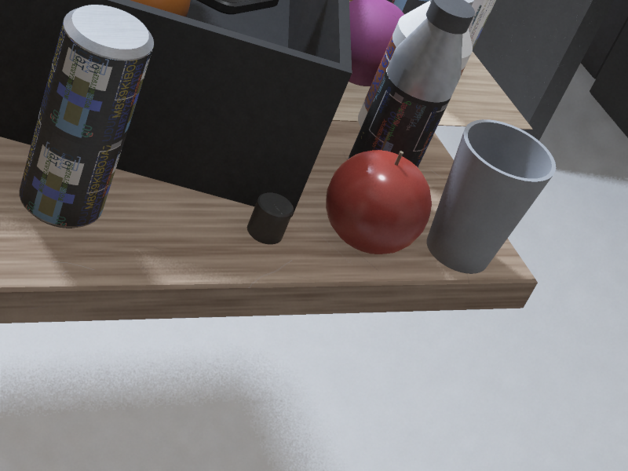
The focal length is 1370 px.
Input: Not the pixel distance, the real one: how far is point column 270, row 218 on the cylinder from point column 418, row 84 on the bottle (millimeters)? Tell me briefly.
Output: About 138 millimetres.
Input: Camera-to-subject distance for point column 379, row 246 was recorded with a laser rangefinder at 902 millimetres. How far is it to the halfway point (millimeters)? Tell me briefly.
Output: Going by the figure you gave, it's 451 millimetres.
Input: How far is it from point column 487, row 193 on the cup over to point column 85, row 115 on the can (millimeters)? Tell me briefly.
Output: It comes to 274 millimetres.
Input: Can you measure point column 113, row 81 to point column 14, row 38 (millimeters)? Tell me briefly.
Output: Straight line: 107 millimetres.
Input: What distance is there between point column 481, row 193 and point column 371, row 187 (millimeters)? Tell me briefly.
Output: I get 75 millimetres.
